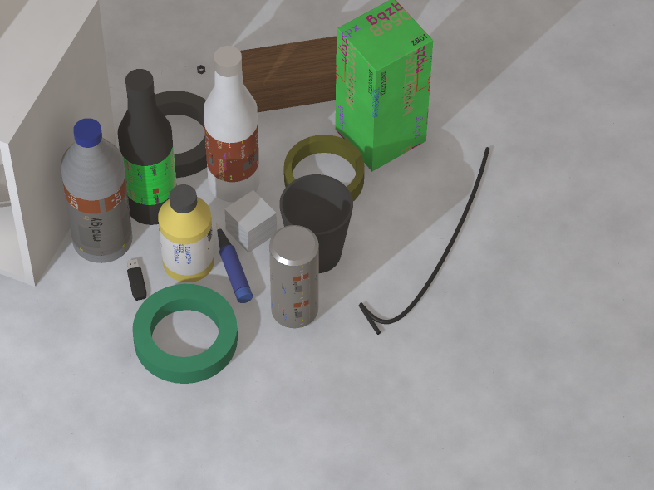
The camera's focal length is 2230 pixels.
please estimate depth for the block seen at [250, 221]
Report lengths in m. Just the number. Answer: 2.51
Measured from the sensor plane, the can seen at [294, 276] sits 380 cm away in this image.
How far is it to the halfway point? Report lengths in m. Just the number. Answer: 1.9
